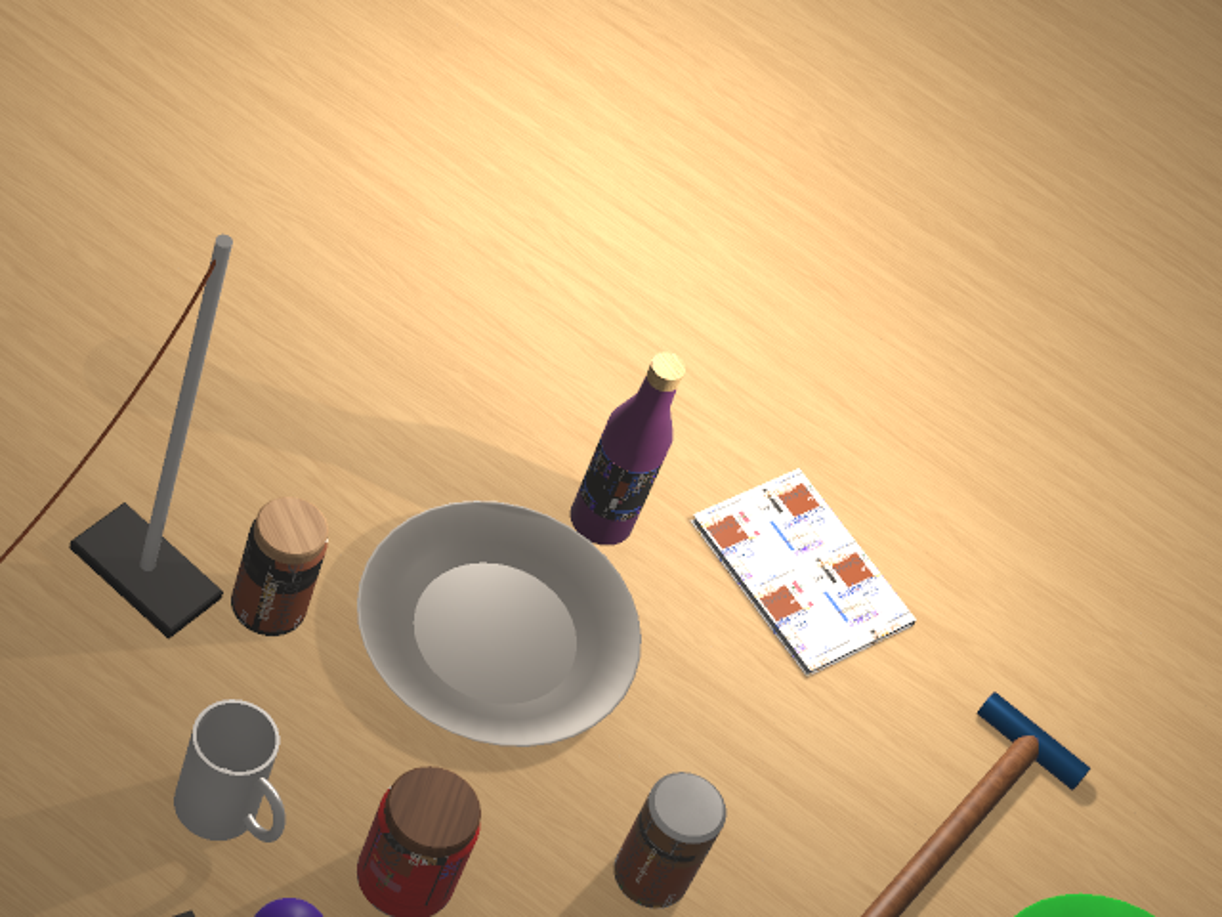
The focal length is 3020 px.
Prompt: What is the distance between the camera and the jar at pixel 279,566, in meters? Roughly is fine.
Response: 2.5 m

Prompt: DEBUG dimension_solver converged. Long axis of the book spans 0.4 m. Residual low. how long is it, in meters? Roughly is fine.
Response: 0.4 m

